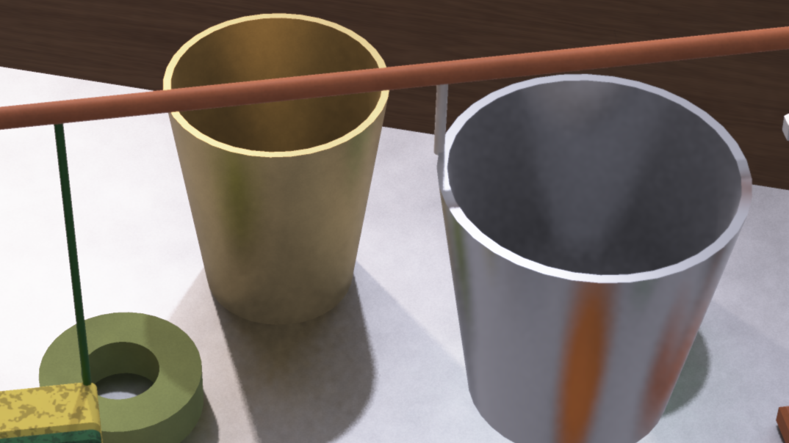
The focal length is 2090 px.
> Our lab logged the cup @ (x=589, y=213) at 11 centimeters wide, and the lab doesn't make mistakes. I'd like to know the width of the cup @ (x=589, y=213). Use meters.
0.11 metres
